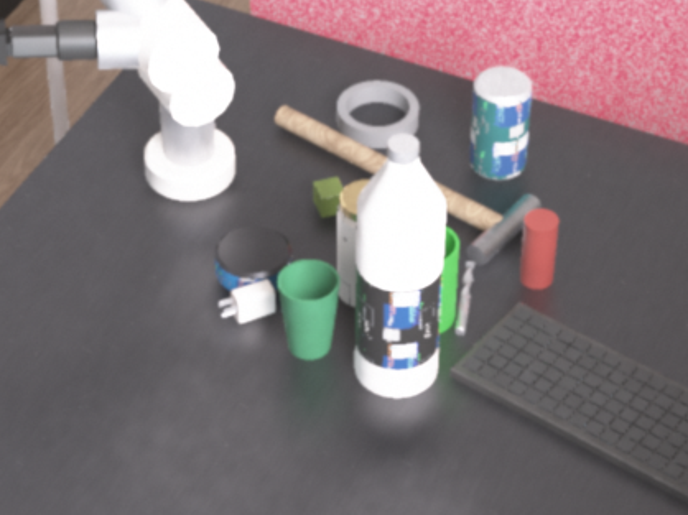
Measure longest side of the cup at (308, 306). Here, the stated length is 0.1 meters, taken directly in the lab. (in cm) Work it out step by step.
Physical size = 10.0 cm (your figure)
So the length is 10.0 cm.
